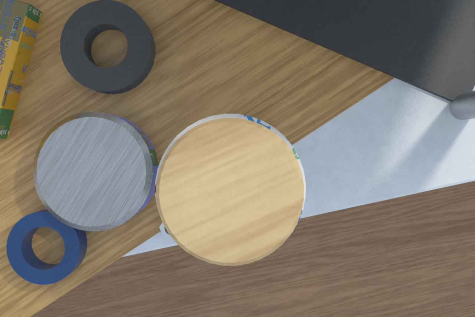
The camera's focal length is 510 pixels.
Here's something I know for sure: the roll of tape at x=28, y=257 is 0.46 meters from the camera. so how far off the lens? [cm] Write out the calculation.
Depth = 46.0 cm (given)
No estimate is needed, so the answer is 46.0 cm.
